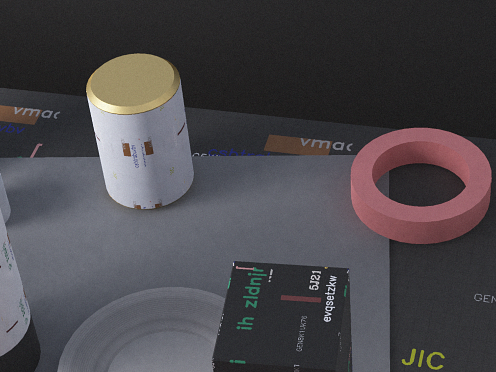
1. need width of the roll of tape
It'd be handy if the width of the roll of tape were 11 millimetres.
108 millimetres.
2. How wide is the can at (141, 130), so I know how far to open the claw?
72 millimetres.
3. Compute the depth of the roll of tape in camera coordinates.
972 millimetres.
